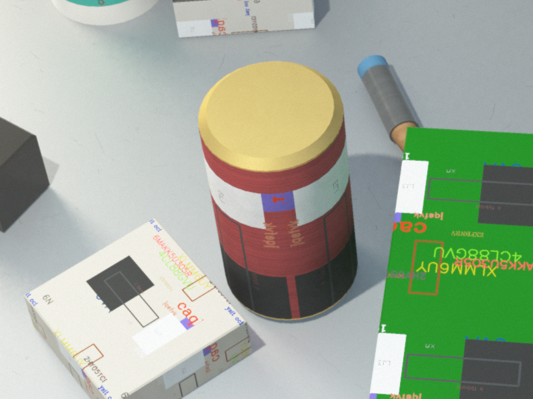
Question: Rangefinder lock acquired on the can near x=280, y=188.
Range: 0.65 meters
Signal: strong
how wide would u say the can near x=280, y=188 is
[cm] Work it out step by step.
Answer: Depth = 65.0 cm (given)
Edge pixels: (211, 197), (350, 184)
Apparent span = sqrt((350 - 211)**2 + (197 - 184)**2) = 140 px
Focal length ~ 1950 px
Real span = depth * apparent span / focal length = 65.0 * 140 / 1950 = 4.7 cm
